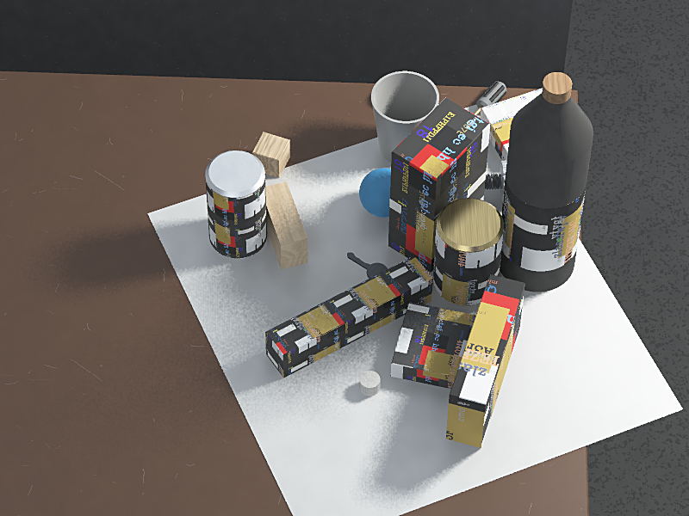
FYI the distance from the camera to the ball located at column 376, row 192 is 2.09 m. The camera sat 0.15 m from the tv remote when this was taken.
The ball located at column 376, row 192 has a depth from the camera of 2.09 m.
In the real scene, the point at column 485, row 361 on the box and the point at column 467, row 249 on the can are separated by 0.1 m, point to point.
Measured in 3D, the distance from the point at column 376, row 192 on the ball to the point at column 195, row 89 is 0.23 m.
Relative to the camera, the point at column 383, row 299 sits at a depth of 2.03 m.
